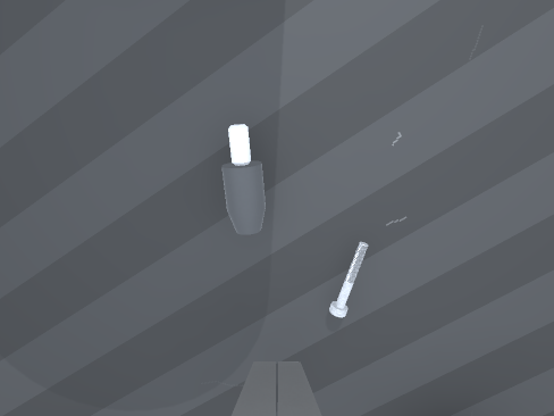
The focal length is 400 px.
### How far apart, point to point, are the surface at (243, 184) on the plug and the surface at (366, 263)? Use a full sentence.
The distance from the surface at (243, 184) on the plug to the surface at (366, 263) is 49 mm.

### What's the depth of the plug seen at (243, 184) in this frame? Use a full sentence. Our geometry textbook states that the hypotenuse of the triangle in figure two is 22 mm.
Seen from the camera, the plug seen at (243, 184) lies at a depth of 111 mm.

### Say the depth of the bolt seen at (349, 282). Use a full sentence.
Along the camera's viewing axis, the bolt seen at (349, 282) is 127 mm out.

